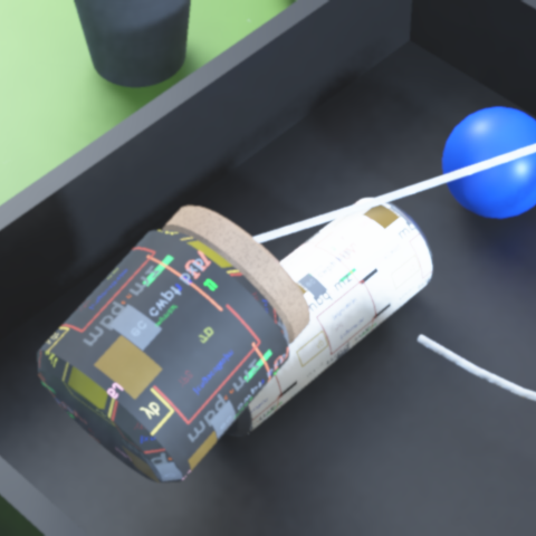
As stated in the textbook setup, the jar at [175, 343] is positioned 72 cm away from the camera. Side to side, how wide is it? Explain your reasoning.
Distance = 72.0 cm (your figure)
Edge pixels: (107, 278), (247, 405)
Span in the image = √((247 - 107)² + (405 - 278)²) = 189 px
Focal length ≈ 1730 px
True span = distance · span in the image / focal length = 72.0 · 189 / 1730 = 7.9 cm
